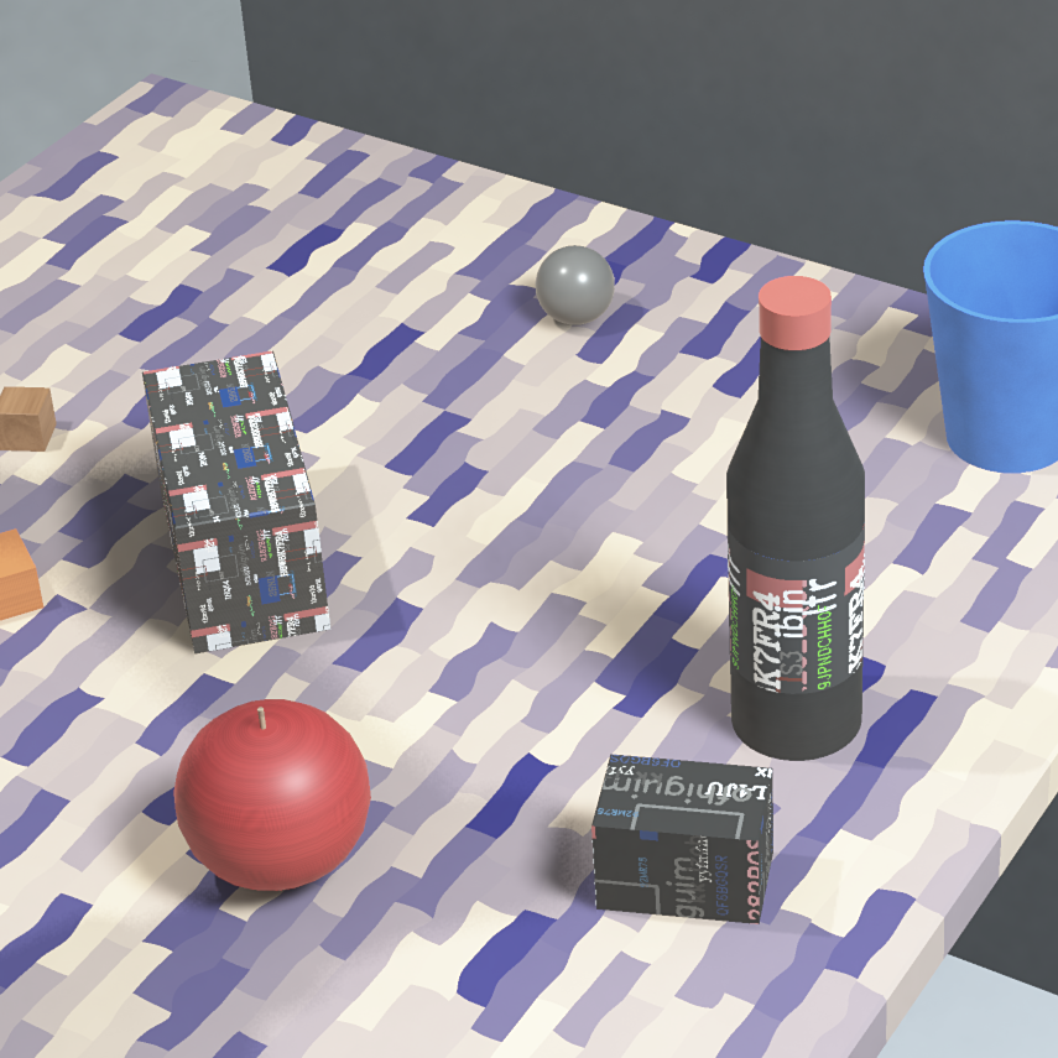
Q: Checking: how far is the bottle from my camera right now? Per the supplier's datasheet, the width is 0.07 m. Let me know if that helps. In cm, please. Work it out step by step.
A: True size = 7.0 cm (as stated)
Edge pixels: (728, 518), (864, 518)
Size in the image = 864 - 728 = 136 px
Focal length ≈ 3080 px
Distance = focal length * true size / size in the image = 3080 * 7.0 / 136 = 158.5 cm
